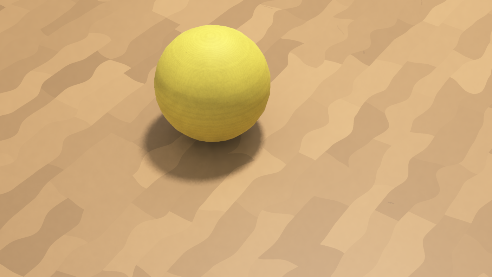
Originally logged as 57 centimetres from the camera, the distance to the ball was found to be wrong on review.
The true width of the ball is 5.5 centimetres.
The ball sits 42.4 centimetres from the camera.
